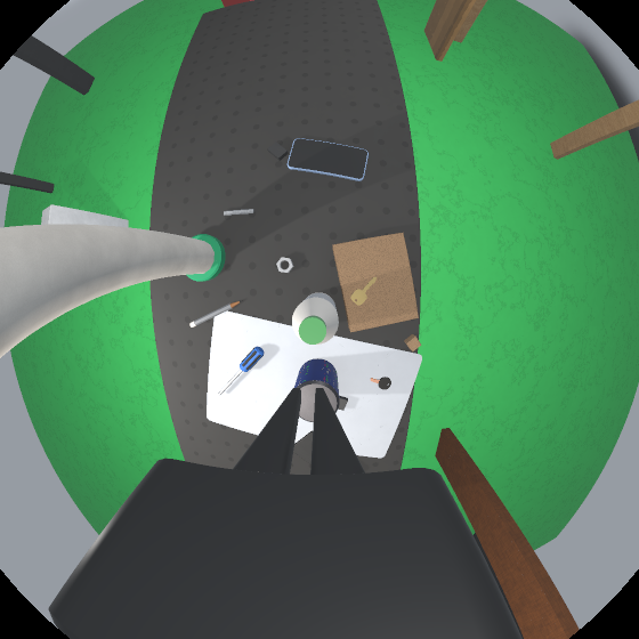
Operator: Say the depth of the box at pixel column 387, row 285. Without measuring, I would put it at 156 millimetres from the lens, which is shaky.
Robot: I'd say 399 millimetres.
